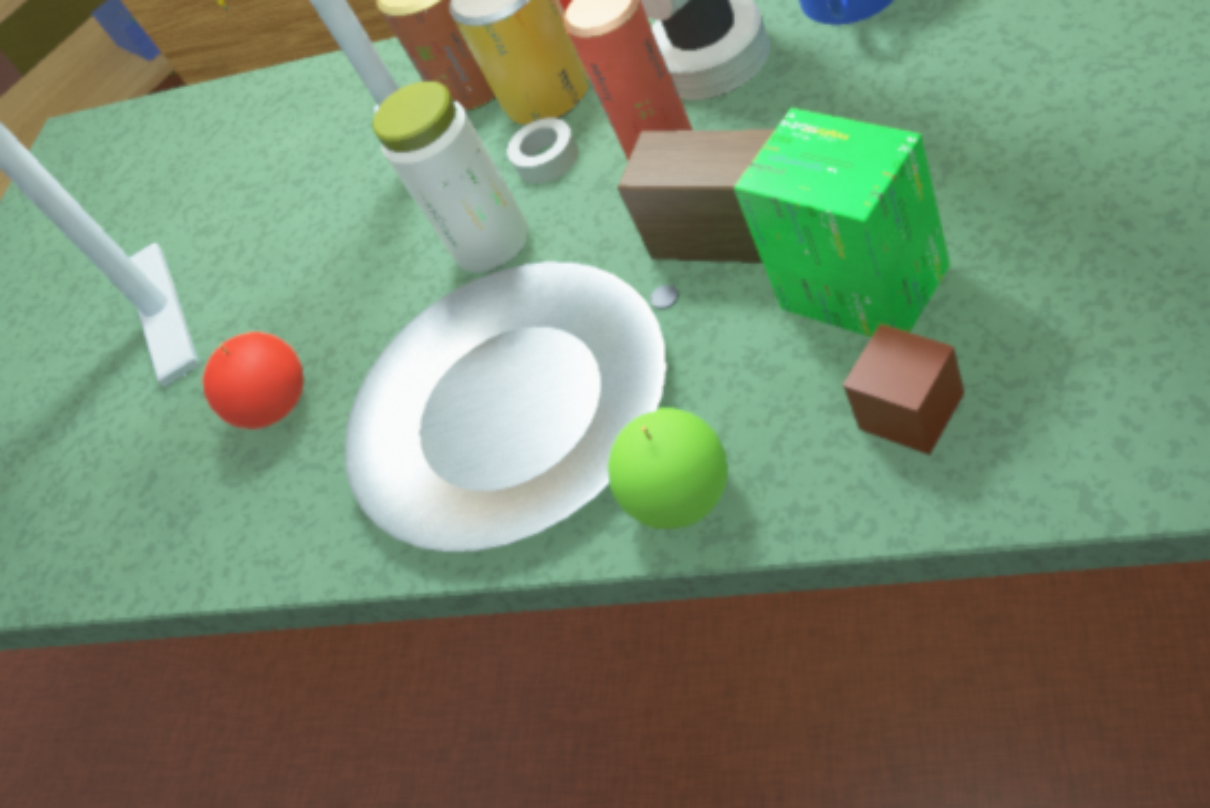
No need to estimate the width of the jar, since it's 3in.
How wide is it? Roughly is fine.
3in
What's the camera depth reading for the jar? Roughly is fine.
Roughly 42in
